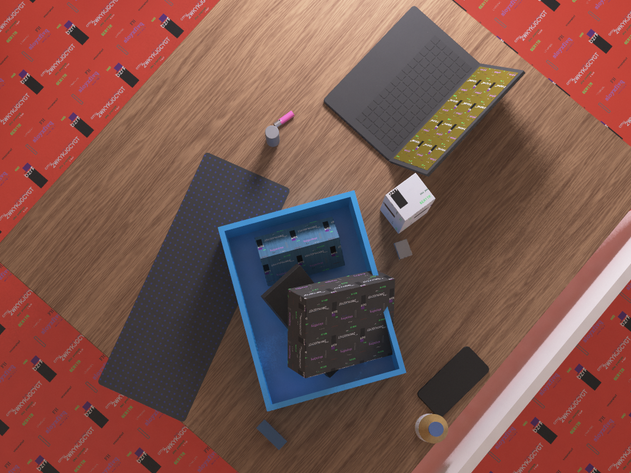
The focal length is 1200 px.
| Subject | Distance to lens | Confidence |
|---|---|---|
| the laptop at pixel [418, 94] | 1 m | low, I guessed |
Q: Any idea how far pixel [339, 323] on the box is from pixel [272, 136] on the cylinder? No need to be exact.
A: ~0.4 m
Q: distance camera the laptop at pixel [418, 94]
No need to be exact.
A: Around 2.7 m.
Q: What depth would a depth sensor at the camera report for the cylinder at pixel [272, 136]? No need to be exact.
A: Looks like 2.6 m.
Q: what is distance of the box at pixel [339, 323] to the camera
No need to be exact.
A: The depth is 2.5 m.
